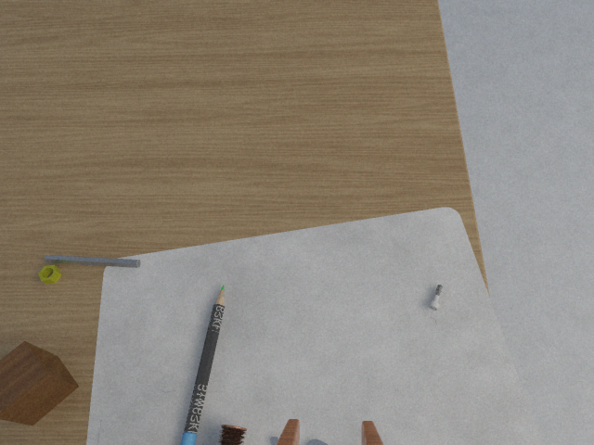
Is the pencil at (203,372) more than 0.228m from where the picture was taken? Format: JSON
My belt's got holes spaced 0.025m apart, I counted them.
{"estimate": true}
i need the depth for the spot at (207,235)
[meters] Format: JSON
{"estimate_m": 0.38}
